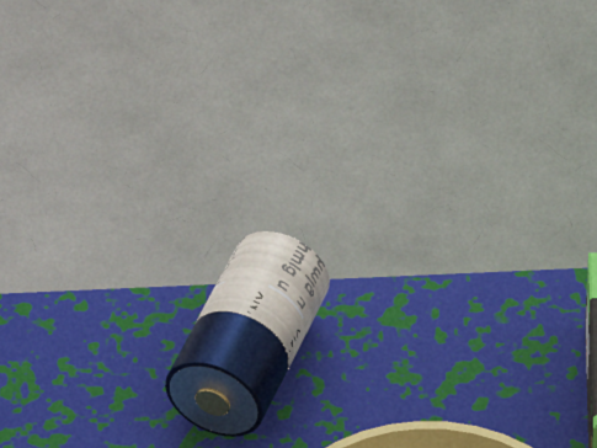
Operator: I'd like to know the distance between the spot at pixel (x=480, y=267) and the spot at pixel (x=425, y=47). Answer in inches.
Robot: around 9 in
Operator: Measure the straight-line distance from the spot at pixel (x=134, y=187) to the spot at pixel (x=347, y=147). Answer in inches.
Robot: around 6 in
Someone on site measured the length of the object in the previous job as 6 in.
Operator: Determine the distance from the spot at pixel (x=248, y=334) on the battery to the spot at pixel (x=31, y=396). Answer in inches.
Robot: around 3 in
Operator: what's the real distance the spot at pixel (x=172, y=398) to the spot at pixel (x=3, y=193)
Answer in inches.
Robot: around 50 in
